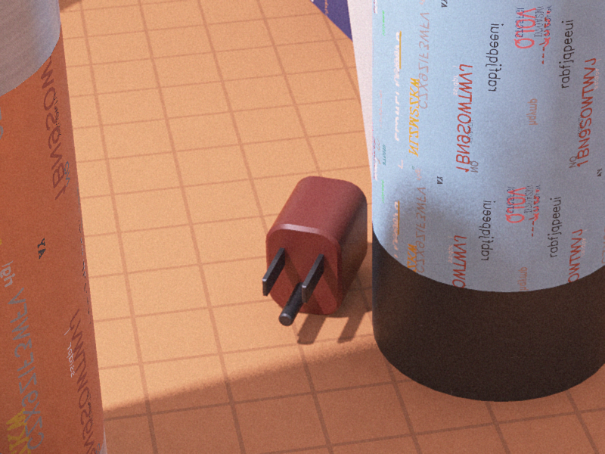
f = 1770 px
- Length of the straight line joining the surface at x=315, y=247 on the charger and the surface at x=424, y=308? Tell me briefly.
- approx 1.9 inches
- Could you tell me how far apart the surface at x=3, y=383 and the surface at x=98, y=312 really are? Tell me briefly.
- It comes to 6.6 inches.
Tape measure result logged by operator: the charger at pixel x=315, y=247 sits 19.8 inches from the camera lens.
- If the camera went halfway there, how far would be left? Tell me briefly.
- Going by the figure you gave, it's 9.9 inches.
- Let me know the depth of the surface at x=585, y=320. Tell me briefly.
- 18.7 inches from the camera.
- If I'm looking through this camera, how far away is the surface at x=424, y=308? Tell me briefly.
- That's 18.7 inches.
